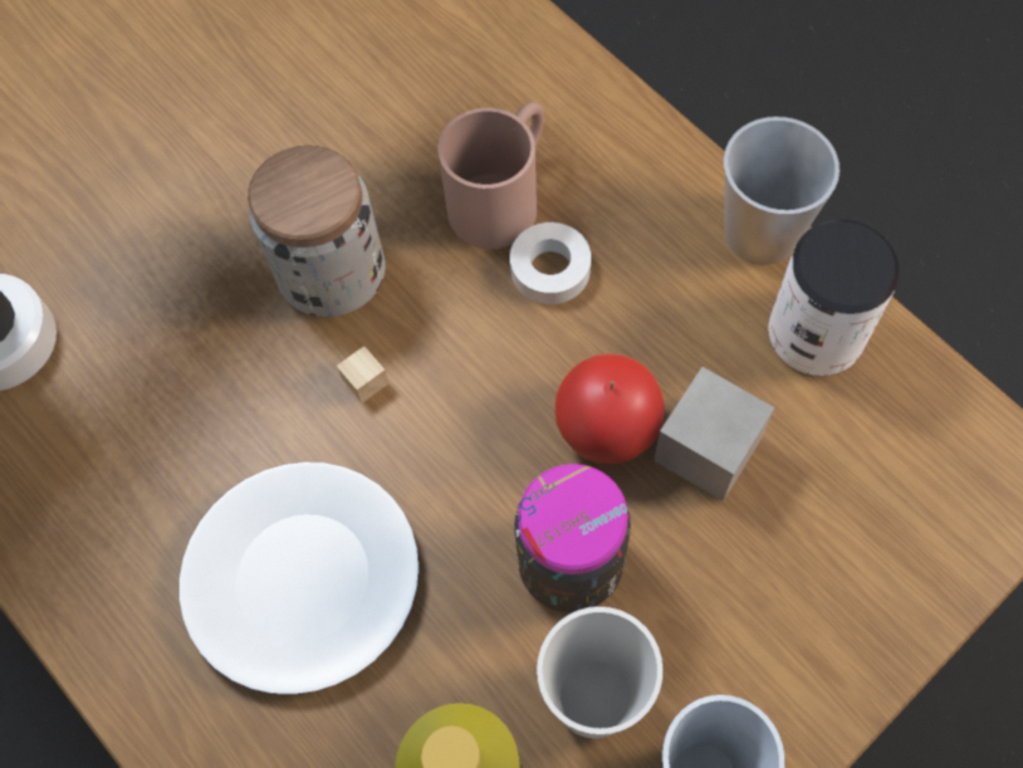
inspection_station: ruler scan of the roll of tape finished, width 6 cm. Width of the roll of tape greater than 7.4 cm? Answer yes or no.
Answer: no
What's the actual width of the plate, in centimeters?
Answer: 15.7 cm wide.
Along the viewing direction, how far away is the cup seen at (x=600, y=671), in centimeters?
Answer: It's 80.5 cm away.
